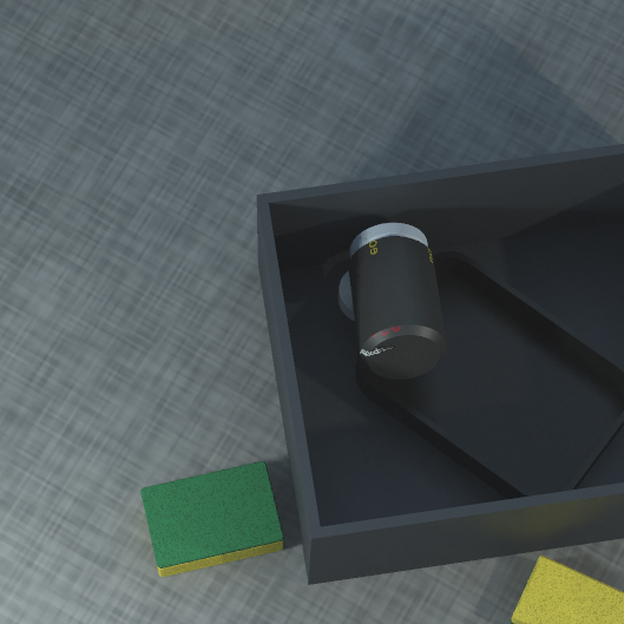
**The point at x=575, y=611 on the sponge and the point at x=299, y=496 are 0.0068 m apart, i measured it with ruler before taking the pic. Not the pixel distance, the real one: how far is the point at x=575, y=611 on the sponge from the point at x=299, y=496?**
That 0.0068 m doesn't fit this picture. I'd estimate 0.26 m.

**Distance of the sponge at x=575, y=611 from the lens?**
1.94 m.

